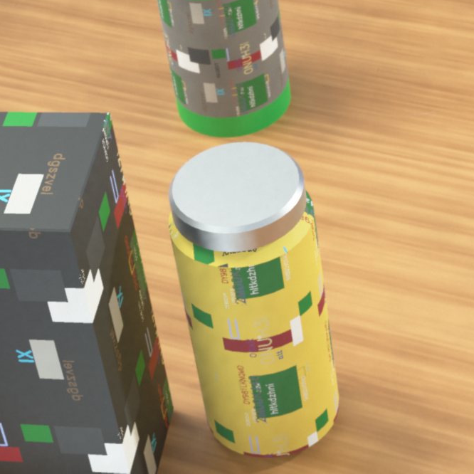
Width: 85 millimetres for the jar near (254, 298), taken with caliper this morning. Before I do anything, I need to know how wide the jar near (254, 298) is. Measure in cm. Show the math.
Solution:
Actual size = 8.5 cm (as stated)
No estimate is needed, so the answer is 8.5 cm.
